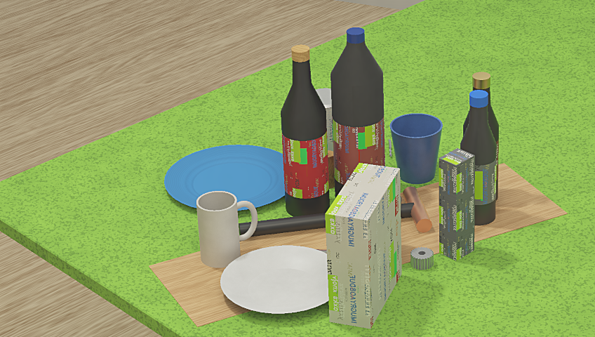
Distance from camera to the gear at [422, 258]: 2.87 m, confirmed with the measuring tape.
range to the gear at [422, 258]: 2.87 m
